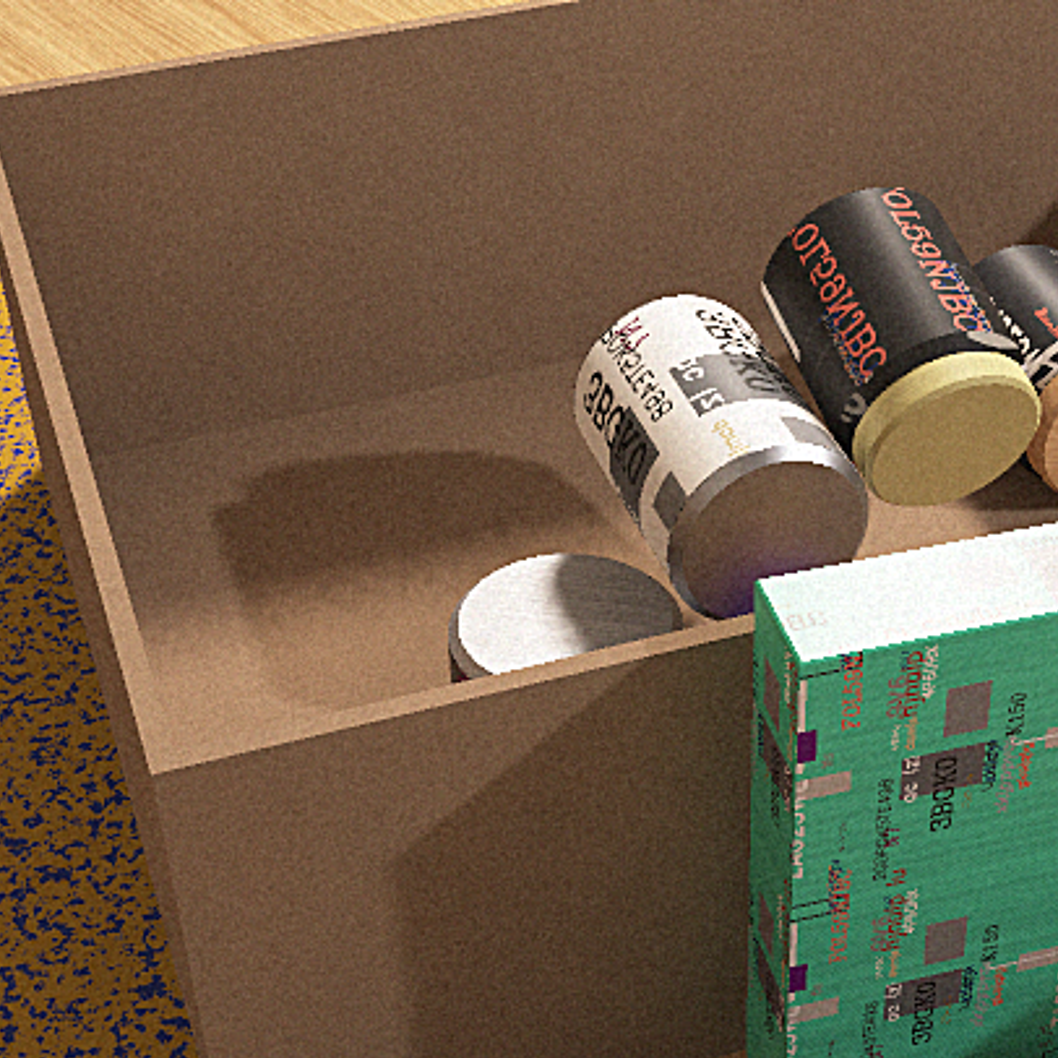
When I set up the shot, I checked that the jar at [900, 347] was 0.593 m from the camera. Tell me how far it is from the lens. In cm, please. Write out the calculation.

Distance from the camera = 59.3 cm, as given
Answer: 59.3 cm
